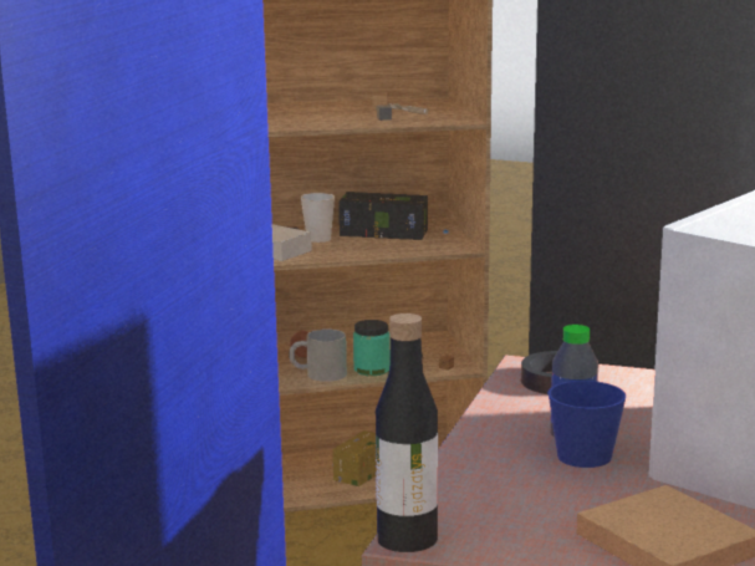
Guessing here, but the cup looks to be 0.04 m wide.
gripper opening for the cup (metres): 0.07
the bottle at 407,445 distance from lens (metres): 1.48
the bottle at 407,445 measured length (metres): 0.24
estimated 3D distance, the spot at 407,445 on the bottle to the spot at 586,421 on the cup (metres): 0.28
